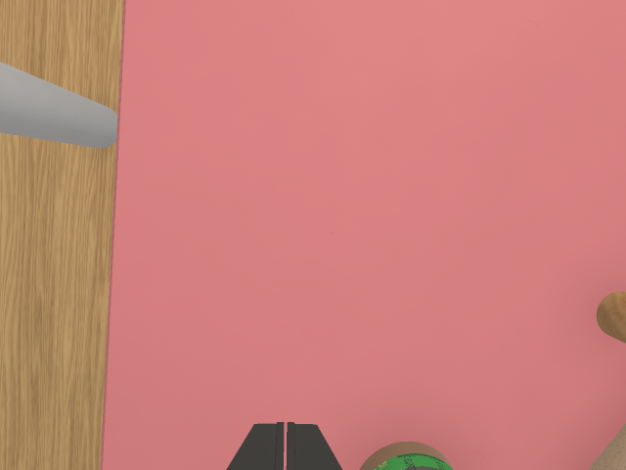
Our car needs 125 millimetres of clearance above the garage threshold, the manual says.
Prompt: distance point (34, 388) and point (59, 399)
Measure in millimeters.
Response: 58 millimetres.

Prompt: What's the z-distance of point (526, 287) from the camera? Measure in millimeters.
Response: 338 millimetres.

